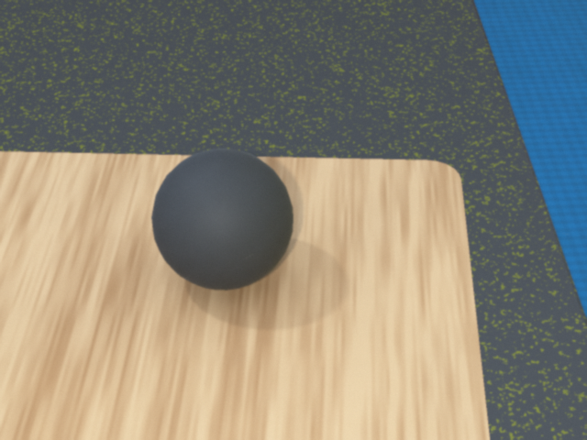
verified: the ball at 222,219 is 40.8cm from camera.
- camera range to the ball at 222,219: 40.8cm
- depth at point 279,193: 42.2cm
